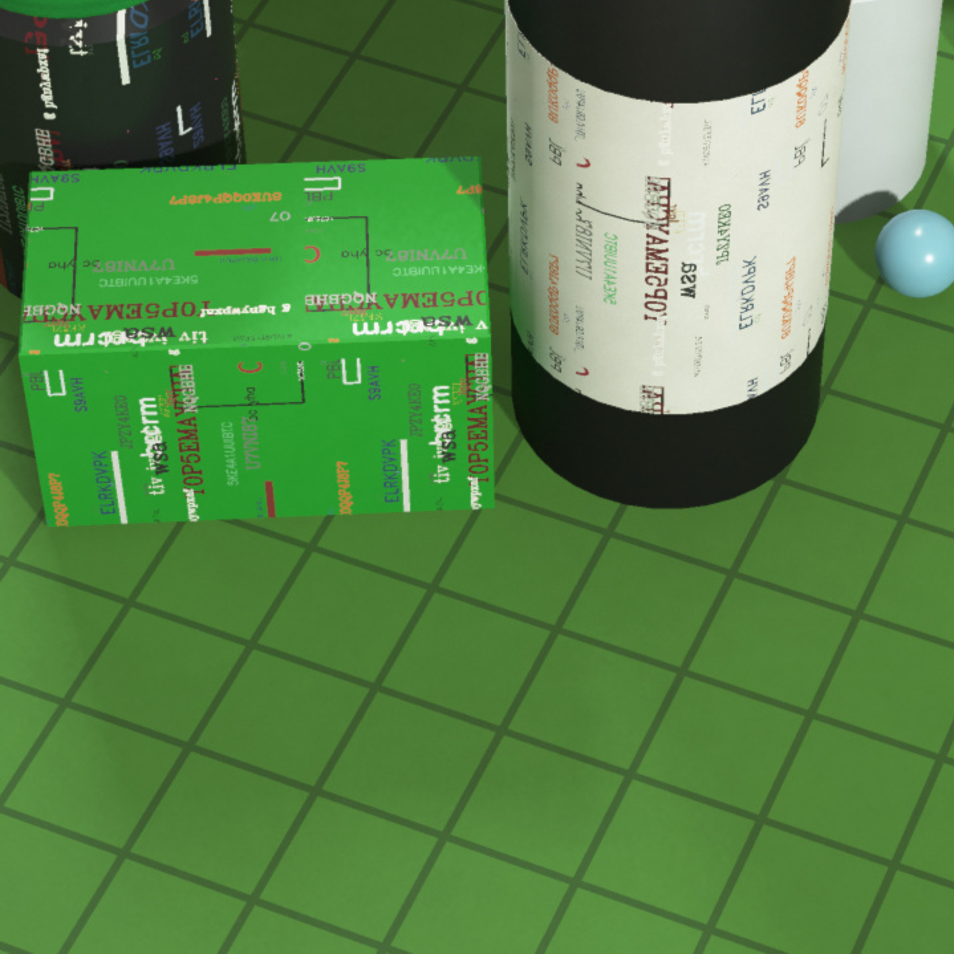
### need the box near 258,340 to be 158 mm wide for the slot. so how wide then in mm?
approximately 122 mm

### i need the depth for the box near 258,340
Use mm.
approximately 939 mm

